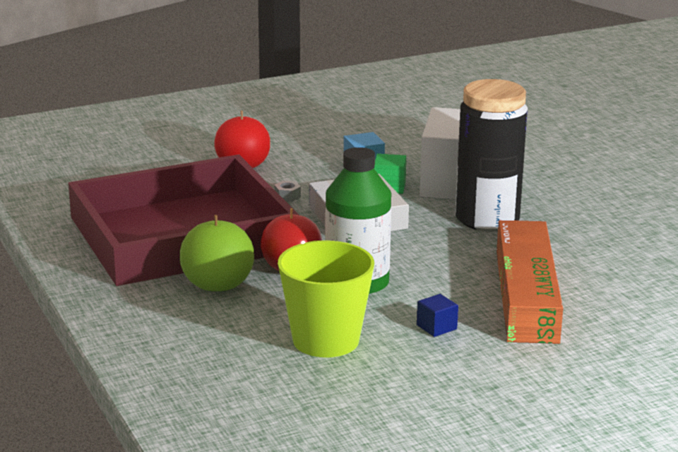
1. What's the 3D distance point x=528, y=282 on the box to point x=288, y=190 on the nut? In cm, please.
35cm.
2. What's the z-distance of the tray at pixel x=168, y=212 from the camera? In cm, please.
154cm.
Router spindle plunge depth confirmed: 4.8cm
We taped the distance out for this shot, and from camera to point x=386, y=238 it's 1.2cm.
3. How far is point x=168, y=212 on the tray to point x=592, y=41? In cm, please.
82cm.
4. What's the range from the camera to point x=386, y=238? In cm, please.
Roughly 137cm. The 1.2cm figure must have the wrong number or unit.
